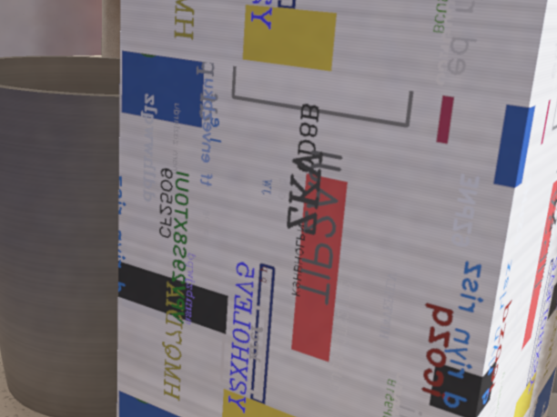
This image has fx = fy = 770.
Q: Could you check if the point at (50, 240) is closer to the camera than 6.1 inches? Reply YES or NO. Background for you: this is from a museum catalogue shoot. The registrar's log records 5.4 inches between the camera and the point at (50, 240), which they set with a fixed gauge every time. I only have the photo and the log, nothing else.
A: YES.
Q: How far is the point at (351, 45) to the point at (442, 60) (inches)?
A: About 0.4 inches.
